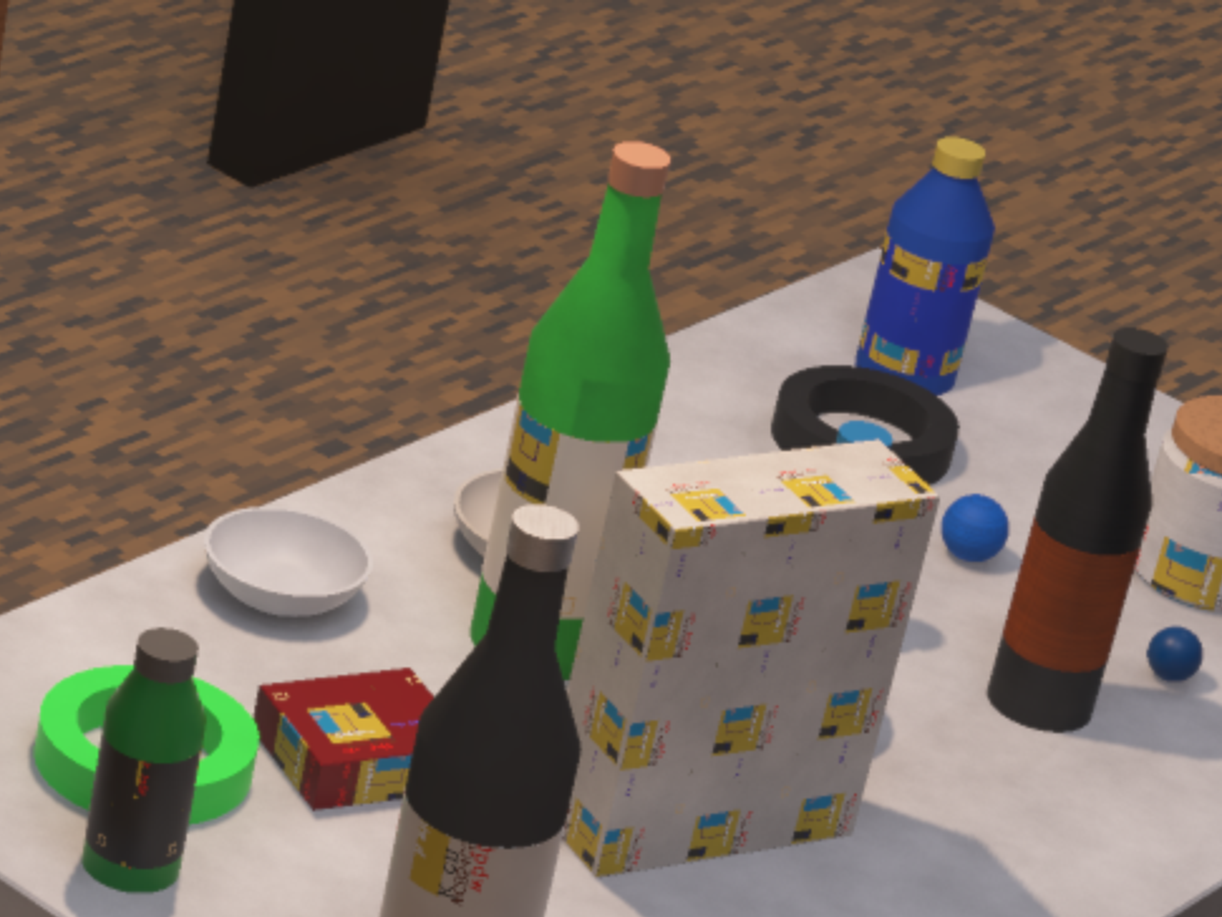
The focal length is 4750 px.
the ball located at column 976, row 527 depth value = 275 cm
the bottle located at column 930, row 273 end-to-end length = 15 cm
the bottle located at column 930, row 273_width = 6 cm
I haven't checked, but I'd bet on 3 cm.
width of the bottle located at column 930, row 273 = 6 cm
